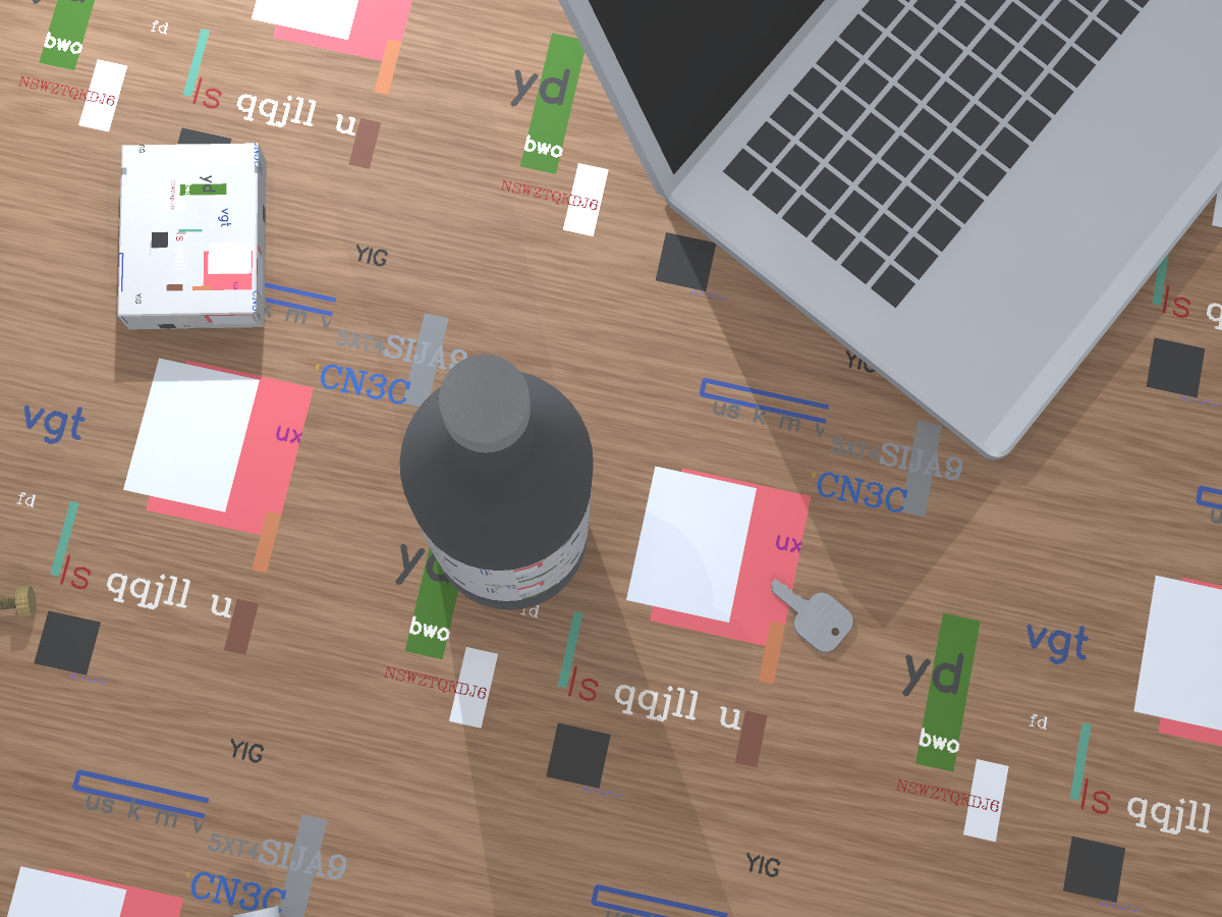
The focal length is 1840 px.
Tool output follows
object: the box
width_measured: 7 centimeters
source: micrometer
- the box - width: 7 centimeters
